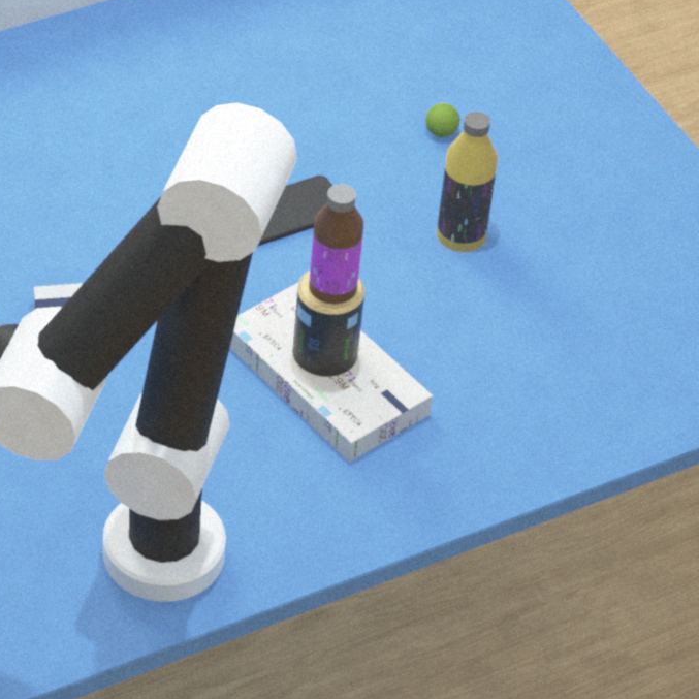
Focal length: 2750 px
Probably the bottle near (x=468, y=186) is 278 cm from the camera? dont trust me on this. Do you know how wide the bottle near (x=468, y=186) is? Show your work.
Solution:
Distance from the camera ≈ 318.6 cm
Edge pixels: (443, 178), (494, 185)
Span in pixels = √((494 - 443)² + (185 - 178)²) = 51 px
Real span = distance from the camera · span in pixels / focal length = 318.6 · 51 / 2750 = 5.9 cm
